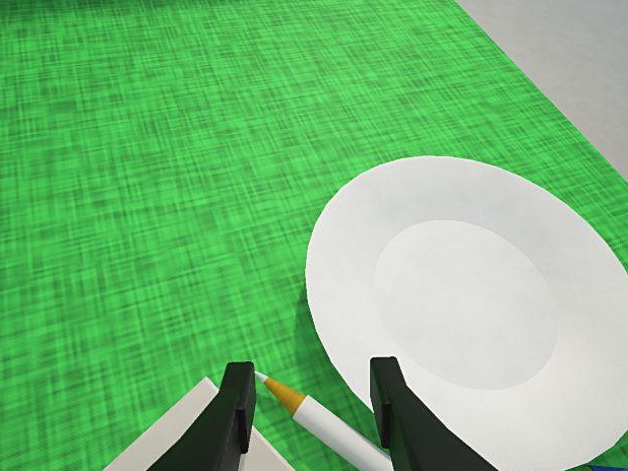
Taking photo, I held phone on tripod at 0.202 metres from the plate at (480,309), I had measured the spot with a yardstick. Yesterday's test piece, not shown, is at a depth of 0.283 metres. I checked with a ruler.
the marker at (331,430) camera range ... 0.16 metres
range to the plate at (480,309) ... 0.202 metres
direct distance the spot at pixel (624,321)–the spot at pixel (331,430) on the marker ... 0.134 metres
